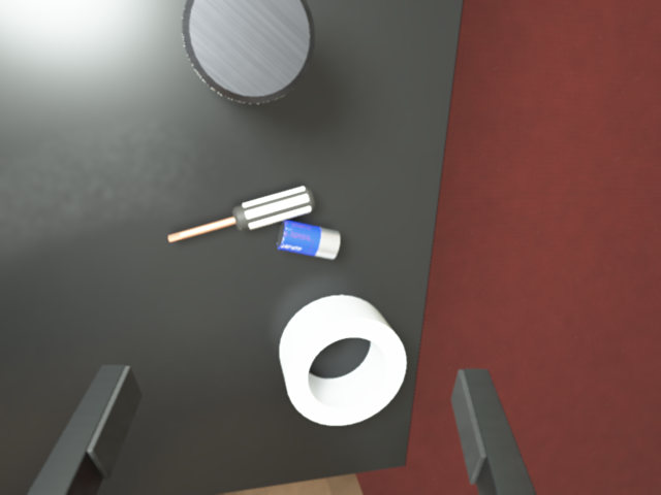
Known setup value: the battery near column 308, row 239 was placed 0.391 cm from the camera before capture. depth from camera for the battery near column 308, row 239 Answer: About 0.391 metres, going by the photo. Is 0.391 cm a typo?
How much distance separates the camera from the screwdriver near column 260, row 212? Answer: 0.377 metres.
